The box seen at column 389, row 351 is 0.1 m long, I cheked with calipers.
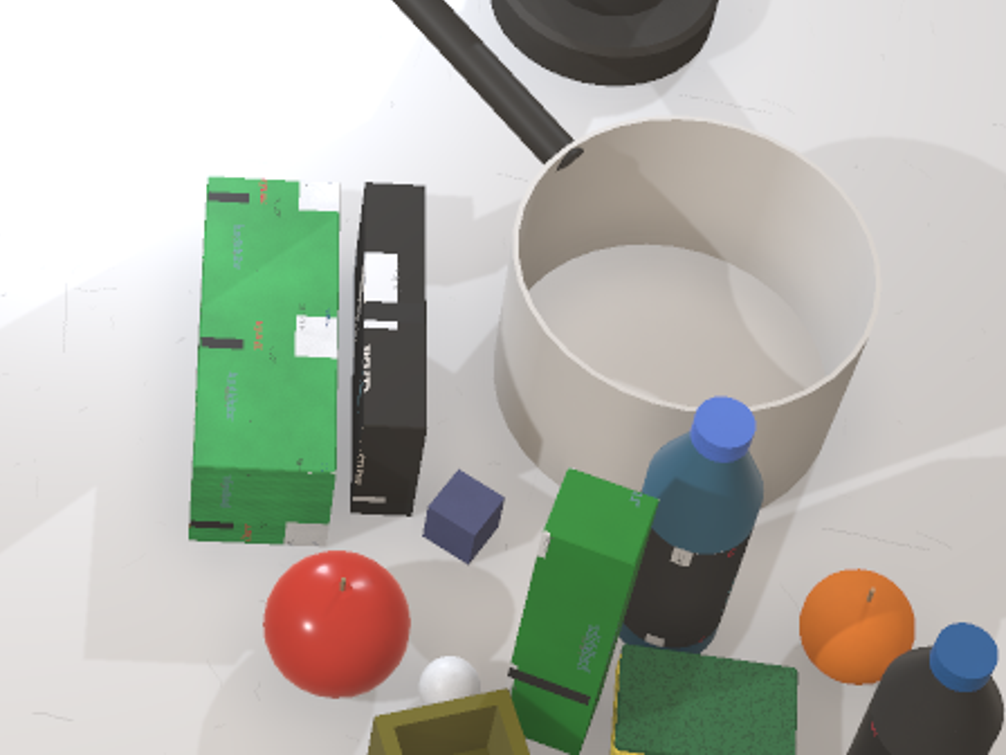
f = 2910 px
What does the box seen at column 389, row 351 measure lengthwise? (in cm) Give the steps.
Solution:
Actual span = 10.0 cm (as stated)
So the length is 10.0 cm.
